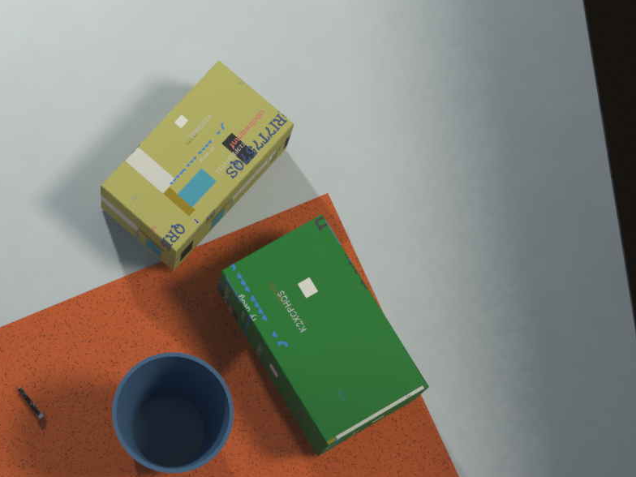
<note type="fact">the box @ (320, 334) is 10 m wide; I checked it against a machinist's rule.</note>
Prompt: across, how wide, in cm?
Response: That 10 m doesn't fit this picture. I'd estimate 10 centimeters.

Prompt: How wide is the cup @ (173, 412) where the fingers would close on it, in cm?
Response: 9 centimeters.

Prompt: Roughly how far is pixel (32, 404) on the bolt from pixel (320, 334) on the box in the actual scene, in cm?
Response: 23 centimeters.

